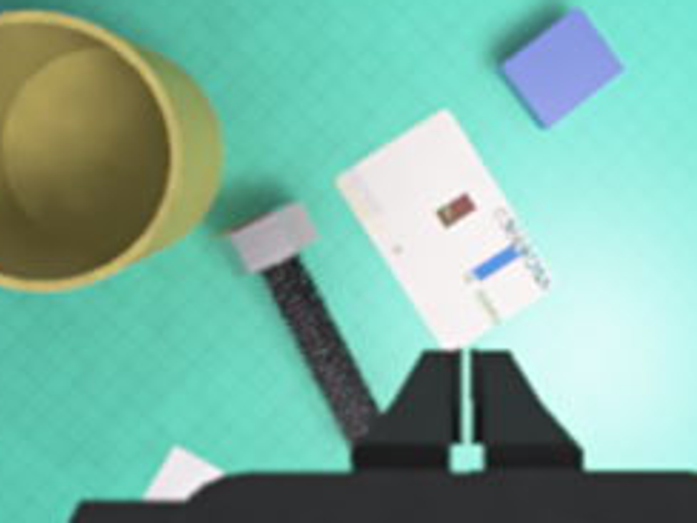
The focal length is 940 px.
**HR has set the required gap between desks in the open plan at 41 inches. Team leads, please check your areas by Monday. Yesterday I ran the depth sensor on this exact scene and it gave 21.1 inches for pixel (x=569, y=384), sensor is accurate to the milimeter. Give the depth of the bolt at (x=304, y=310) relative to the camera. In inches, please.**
About 19.8 inches

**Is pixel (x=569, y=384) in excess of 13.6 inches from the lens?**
Yes

